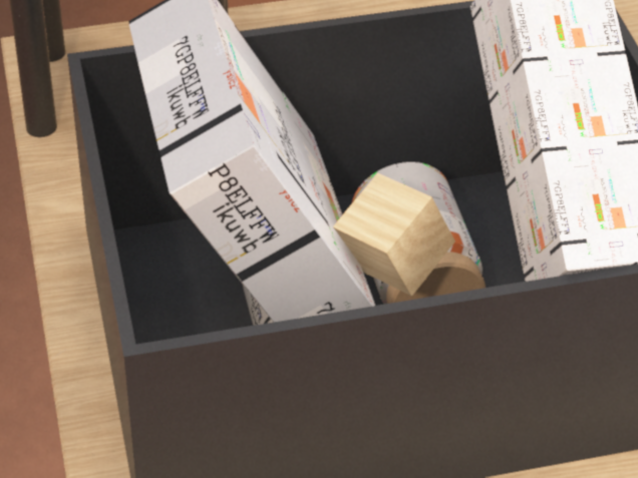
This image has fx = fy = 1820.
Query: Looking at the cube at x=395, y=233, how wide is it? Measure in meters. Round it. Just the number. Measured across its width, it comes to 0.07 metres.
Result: 0.07
